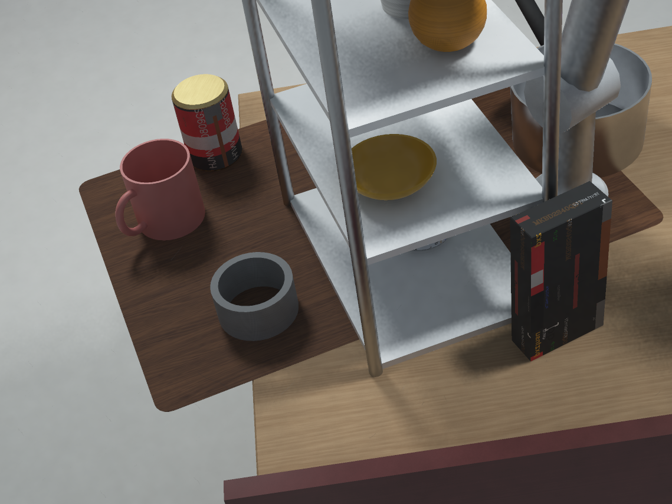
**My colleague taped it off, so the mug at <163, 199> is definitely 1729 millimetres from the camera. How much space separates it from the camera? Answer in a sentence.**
I'll go with the given 1729 millimetres.

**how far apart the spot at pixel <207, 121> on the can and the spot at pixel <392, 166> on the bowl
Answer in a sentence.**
I get 446 millimetres.

